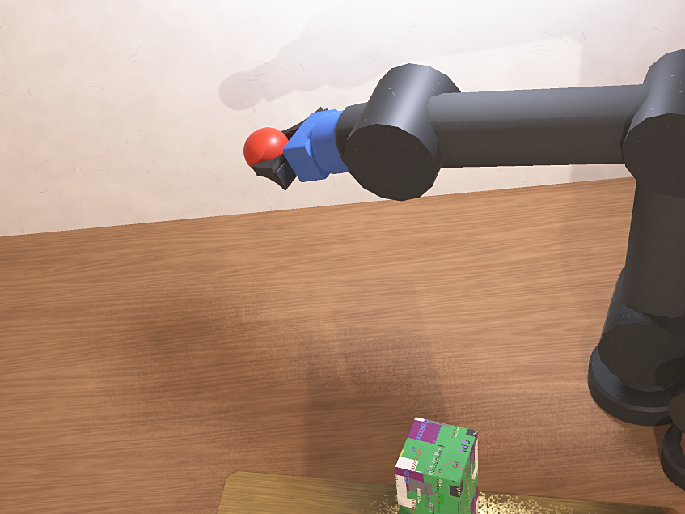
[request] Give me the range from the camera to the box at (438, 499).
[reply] 1.36 m.
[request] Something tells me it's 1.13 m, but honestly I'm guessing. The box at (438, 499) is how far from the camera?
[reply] 1.36 m.
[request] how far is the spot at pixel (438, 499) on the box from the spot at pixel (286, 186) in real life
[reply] 0.43 m.
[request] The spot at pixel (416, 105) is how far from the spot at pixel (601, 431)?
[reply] 0.5 m.
